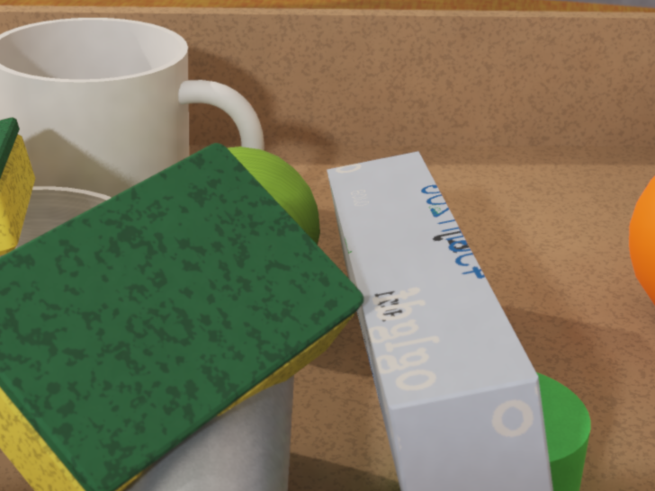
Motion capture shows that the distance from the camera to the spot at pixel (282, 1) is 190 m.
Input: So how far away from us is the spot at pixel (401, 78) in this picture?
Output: Roughly 0.612 m
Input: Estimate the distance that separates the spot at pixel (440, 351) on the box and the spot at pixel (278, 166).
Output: Roughly 0.162 m
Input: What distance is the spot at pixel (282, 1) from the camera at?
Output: It looks closer to 0.874 m, so I'd double-check that 190 m.
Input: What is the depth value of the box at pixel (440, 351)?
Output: Roughly 0.308 m
